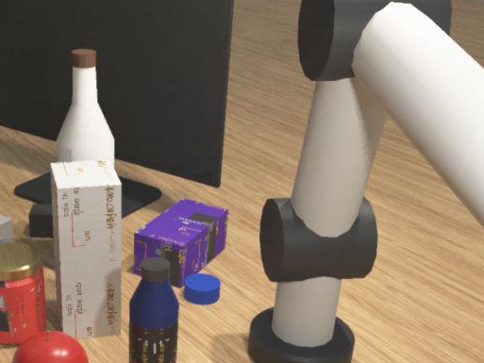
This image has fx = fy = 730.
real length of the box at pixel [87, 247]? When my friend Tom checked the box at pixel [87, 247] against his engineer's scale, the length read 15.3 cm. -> 15.3 cm
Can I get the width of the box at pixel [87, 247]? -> approximately 5.5 cm
